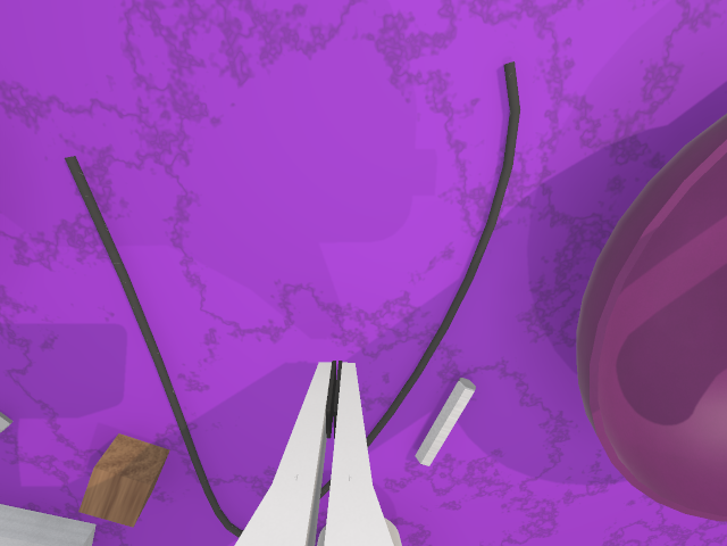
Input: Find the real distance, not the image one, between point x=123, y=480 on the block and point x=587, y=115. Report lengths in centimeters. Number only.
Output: 25
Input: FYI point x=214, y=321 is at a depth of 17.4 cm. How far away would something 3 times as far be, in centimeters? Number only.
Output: 52.2
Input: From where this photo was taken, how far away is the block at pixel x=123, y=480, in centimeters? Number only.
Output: 17.9
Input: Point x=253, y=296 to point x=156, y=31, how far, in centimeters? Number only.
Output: 10.2
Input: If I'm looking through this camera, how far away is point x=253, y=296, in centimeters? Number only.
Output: 17
